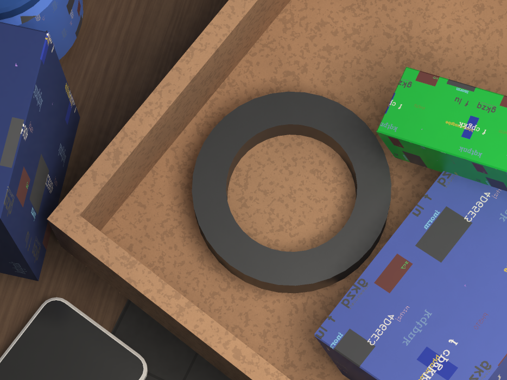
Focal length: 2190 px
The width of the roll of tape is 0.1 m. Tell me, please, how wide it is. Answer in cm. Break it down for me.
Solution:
Actual size = 10.0 cm (given)
There's nothing to calculate: the width is 10.0 cm.
